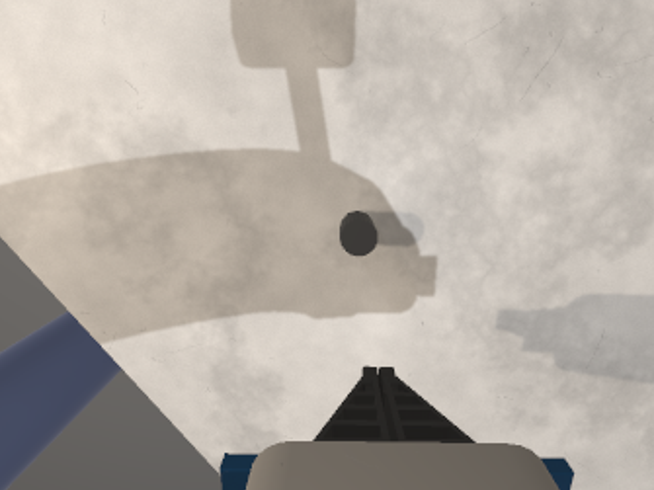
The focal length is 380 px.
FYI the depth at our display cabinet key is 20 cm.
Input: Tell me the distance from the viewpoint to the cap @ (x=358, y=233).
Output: 19.2 cm
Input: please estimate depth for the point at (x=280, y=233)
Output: 22.1 cm
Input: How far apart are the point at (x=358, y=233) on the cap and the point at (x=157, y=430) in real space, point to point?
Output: 120 cm
